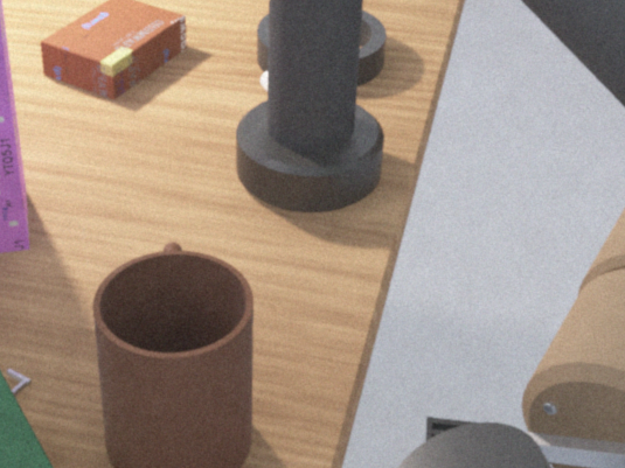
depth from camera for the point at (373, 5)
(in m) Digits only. 0.95
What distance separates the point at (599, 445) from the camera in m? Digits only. 0.392
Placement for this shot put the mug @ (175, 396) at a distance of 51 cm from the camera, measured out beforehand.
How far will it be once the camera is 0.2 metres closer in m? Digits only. 0.31
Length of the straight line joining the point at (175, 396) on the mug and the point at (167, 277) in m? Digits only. 0.07
